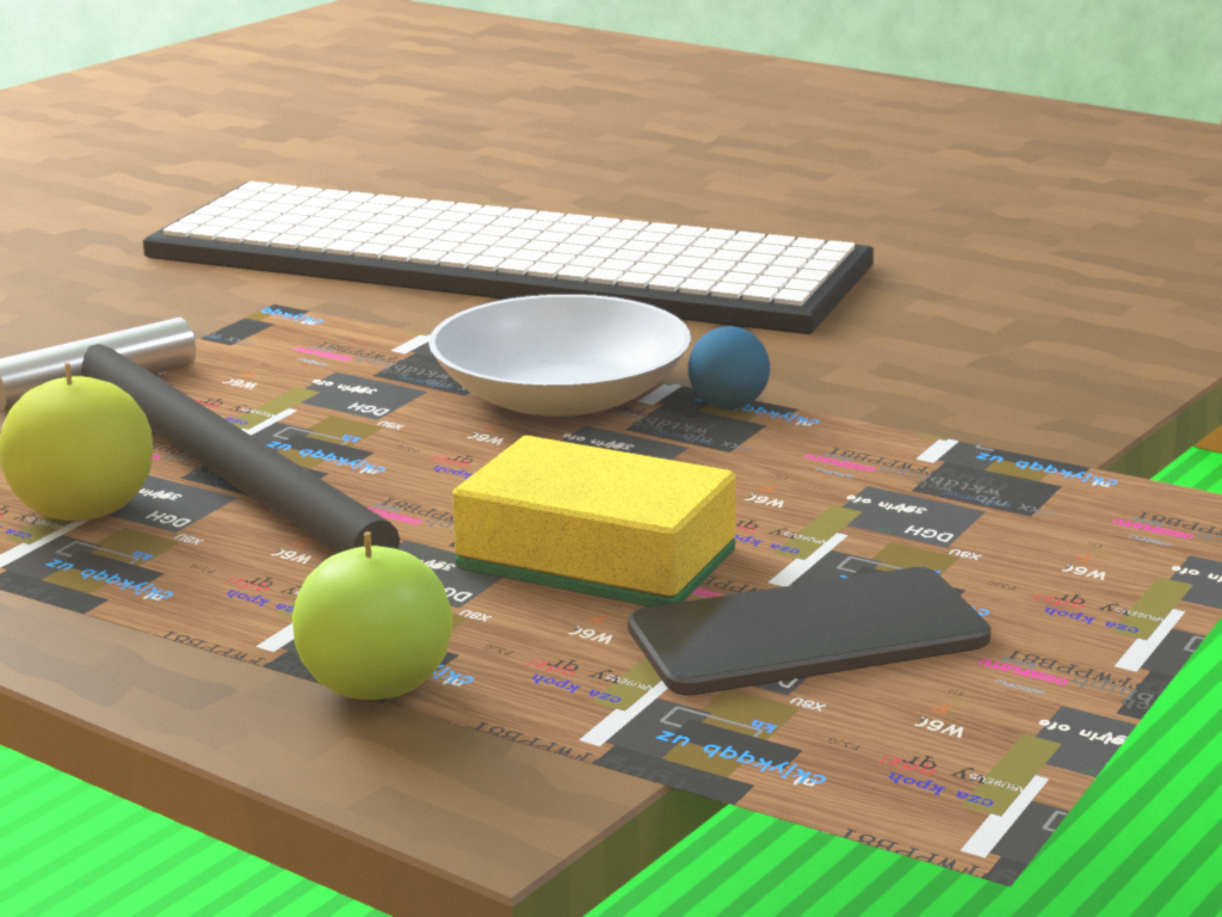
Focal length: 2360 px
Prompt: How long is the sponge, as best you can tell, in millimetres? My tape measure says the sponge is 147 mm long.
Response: 147 mm

